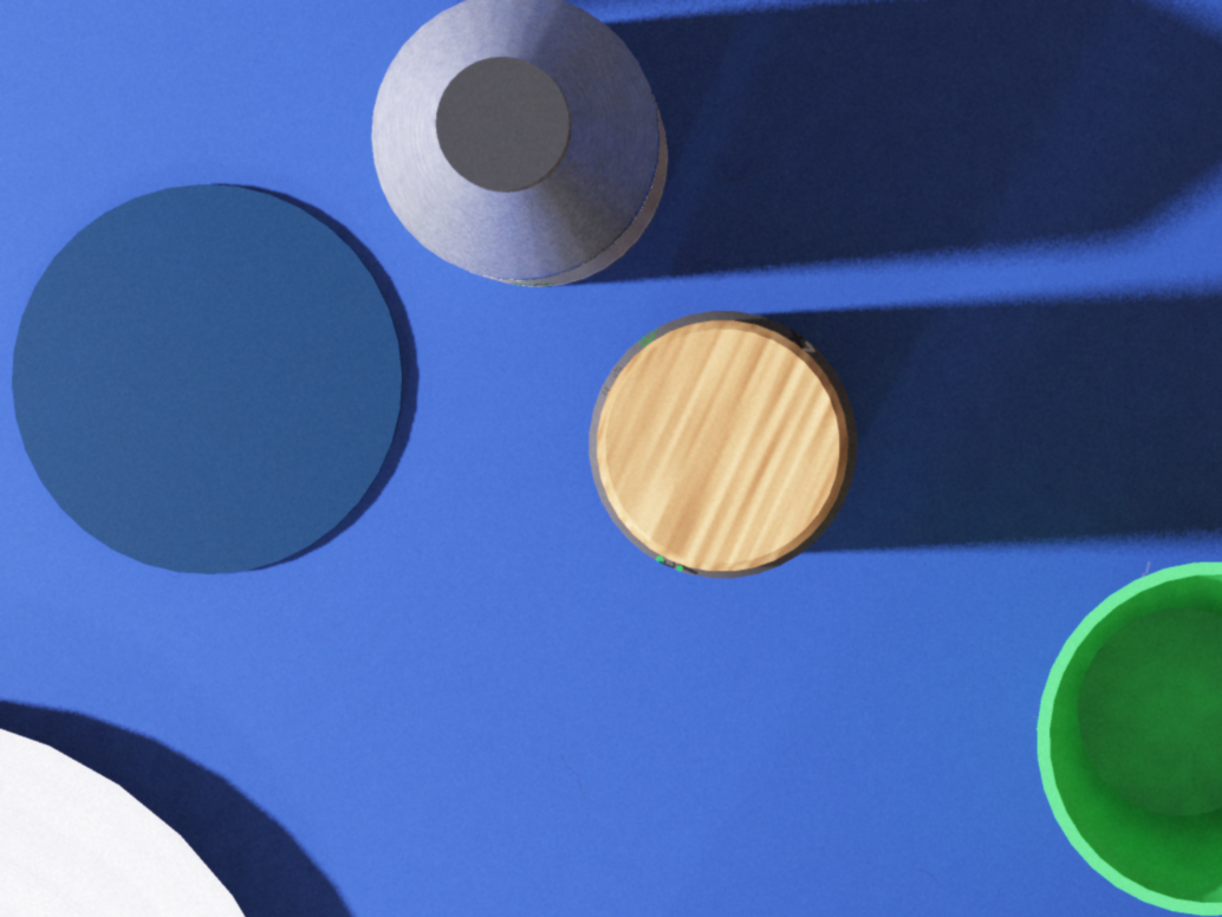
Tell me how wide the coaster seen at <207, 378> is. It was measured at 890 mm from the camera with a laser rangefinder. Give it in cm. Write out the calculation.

Depth = 89.0 cm (from the question)
Edge pixels: (18, 332), (396, 426)
Span in the image = √((396 − 18)² + (426 − 332)²) = 390 px
Focal length ≈ 4560 px
Real span = depth × span in the image / focal length = 89.0 × 390 / 4560 = 7.6 cm
